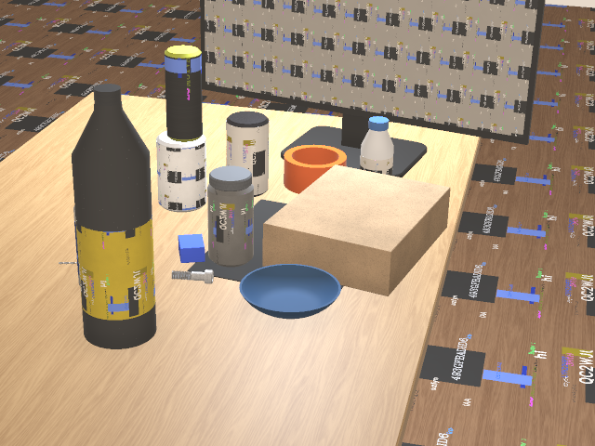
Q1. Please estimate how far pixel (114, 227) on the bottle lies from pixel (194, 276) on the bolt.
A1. 23.5 cm

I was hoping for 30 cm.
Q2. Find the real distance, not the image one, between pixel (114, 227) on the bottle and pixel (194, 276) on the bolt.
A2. 23.5 cm

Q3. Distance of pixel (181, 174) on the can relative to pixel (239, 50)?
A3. 36.2 cm

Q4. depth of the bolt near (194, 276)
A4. 147.9 cm

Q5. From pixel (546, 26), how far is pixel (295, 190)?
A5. 386.9 cm

